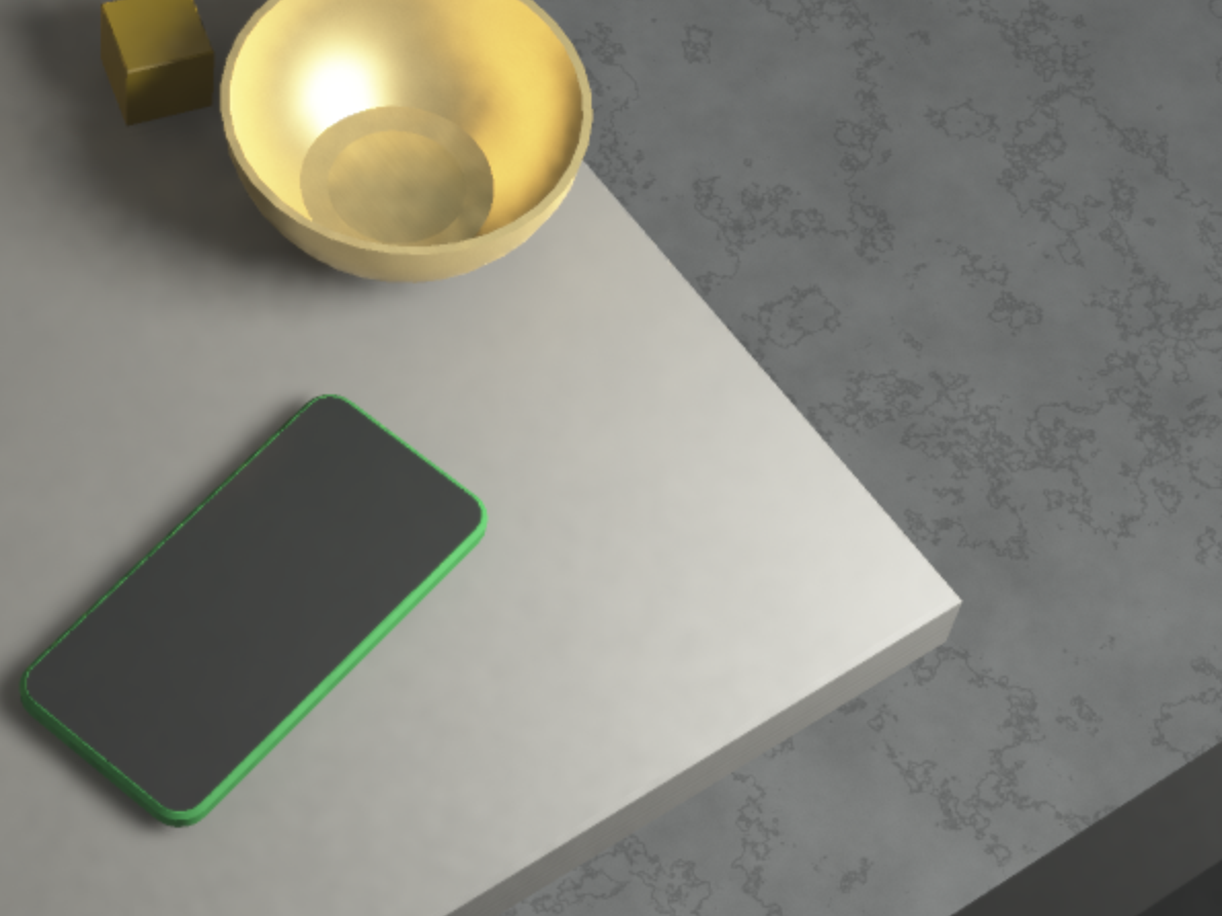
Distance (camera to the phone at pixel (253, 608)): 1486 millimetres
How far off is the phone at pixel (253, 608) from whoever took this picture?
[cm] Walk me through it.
Distance = 148.6 cm (your figure)
No estimate is needed, so the answer is 148.6 cm.
